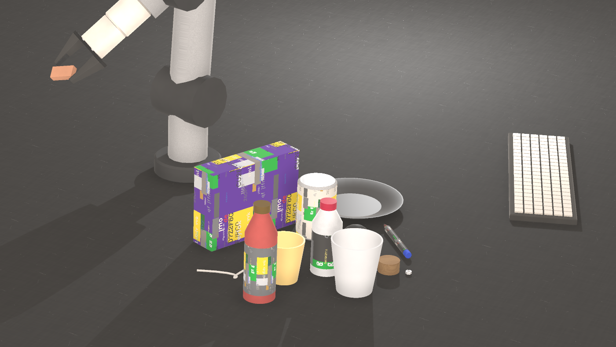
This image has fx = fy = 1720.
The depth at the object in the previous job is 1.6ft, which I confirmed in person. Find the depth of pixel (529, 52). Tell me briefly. About 14ft.
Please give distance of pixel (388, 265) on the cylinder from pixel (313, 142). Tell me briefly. approx 2.1ft
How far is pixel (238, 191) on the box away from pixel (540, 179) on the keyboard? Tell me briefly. approx 2.3ft
